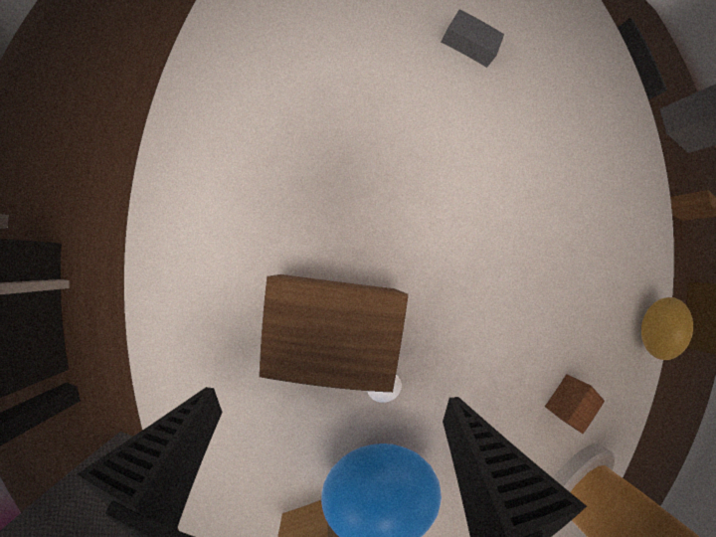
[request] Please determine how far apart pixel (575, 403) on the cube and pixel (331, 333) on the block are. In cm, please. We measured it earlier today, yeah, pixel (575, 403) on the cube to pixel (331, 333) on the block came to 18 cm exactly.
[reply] 18 cm
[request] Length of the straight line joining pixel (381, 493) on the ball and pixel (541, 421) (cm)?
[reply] 15 cm
